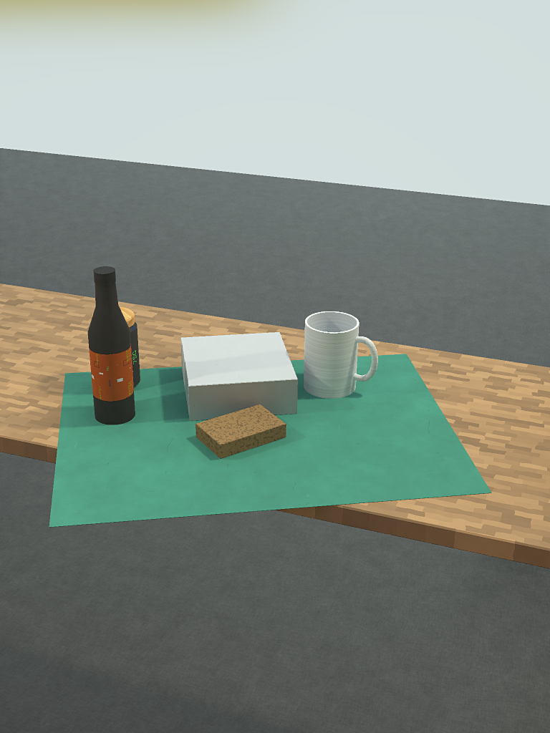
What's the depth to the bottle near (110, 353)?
1.37 m
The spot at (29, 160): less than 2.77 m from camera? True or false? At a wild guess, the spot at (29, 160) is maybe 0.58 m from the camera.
False
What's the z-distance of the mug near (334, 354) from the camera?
1.47 m
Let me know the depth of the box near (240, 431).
1.36 m
